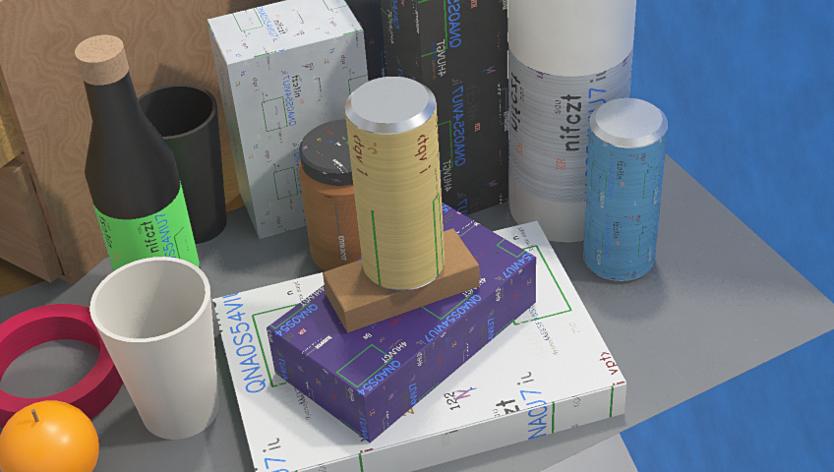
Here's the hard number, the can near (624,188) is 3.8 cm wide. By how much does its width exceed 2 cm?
1.8 cm
